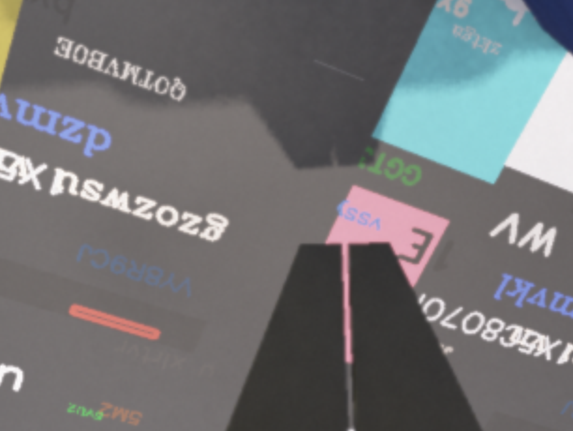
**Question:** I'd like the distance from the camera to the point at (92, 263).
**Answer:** 0.129 meters

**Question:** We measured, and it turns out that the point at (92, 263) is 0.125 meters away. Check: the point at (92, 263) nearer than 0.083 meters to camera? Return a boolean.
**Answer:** false

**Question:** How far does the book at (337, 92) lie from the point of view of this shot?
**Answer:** 0.112 meters

